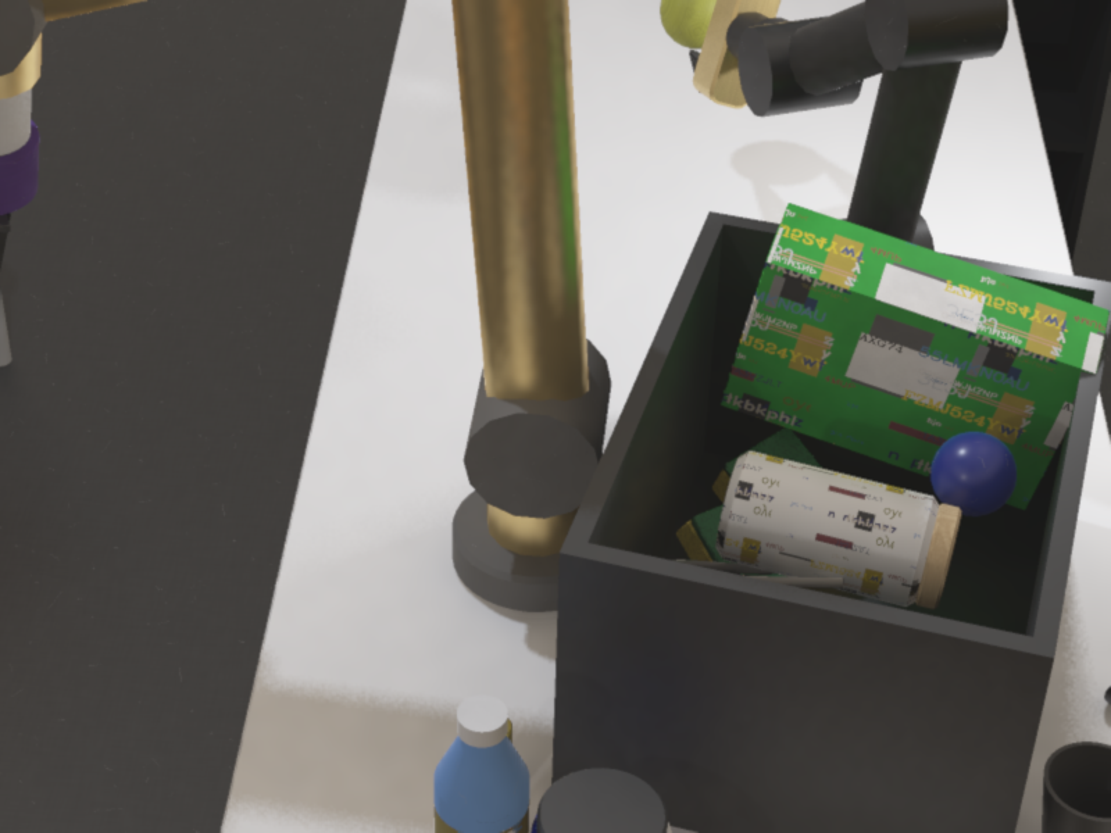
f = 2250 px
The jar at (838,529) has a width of 7 cm.
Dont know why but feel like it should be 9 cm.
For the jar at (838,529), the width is 7 cm.
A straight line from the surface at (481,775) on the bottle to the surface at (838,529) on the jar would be 30 cm long.
